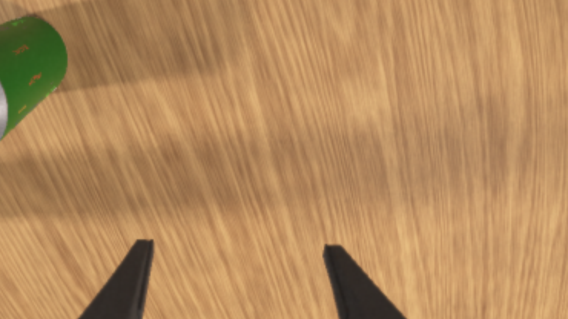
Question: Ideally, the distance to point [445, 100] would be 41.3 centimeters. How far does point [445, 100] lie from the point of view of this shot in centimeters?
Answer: Around 39.3 centimetres

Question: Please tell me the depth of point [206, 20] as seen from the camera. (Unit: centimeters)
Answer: Around 35 centimetres

